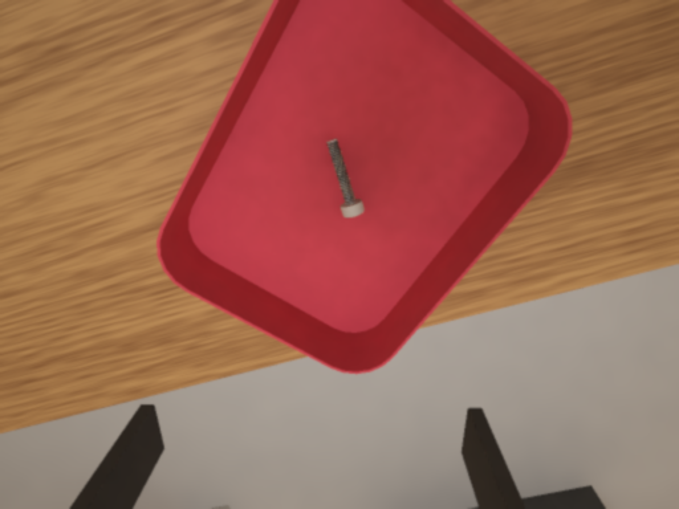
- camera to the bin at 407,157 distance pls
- 38.5 centimeters
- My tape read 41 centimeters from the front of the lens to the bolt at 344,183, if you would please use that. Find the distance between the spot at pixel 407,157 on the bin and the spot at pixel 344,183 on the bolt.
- 7.5 centimeters
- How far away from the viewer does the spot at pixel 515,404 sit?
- 140.4 centimeters
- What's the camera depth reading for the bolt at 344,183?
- 41 centimeters
